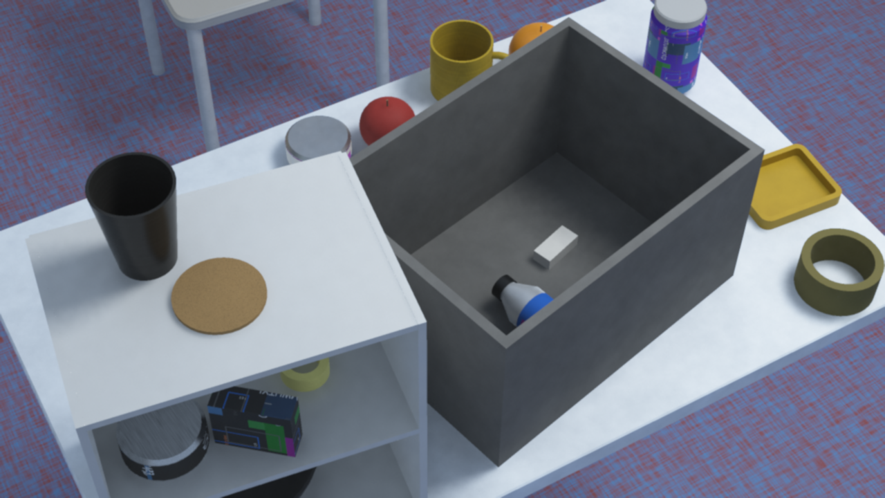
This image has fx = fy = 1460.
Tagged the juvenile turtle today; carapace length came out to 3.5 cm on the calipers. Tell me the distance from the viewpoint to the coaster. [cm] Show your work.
True size ~ 8.5 cm
Edge pixels: (172, 305), (266, 286)
Size in pixels = sqrt((266 - 172)**2 + (305 - 286)**2) = 96 px
Distance from the camera = focal length * true size / size in pixels = 1460 * 8.5 / 96 = 129.3 cm
